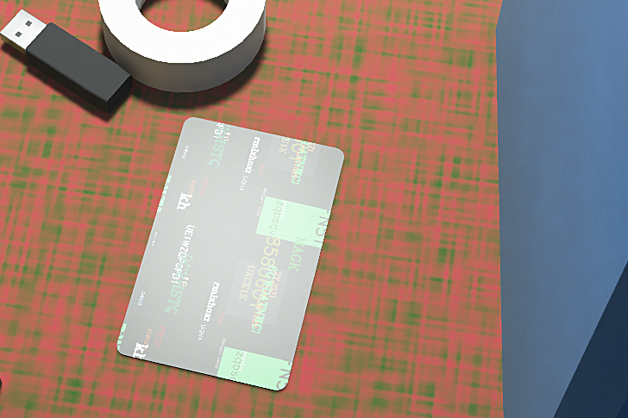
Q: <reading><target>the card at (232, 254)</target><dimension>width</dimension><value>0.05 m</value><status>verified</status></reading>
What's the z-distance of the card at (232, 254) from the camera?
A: The z-distance from the camera to the card at (232, 254) is 0.501 m.
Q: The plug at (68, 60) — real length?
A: The span of the plug at (68, 60) along its longest direction is 0.045 m.
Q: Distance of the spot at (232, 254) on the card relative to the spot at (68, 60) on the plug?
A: Measured point to point, the spot at (68, 60) on the plug and the spot at (232, 254) on the card are 0.08 m apart.
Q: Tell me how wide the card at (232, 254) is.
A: Edge to edge, the card at (232, 254) spans 0.05 m.
